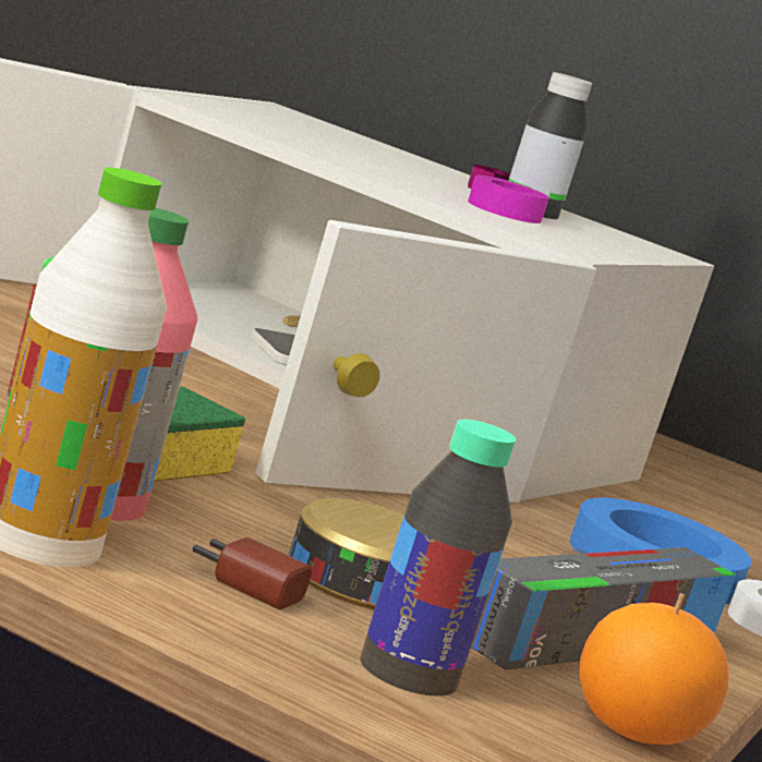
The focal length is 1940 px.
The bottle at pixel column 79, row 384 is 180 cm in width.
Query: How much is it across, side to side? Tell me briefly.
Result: It looks closer to 6.6 cm, so I'd double-check that 180 cm.
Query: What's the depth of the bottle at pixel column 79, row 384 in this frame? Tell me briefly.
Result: 97.1 cm, roughly.
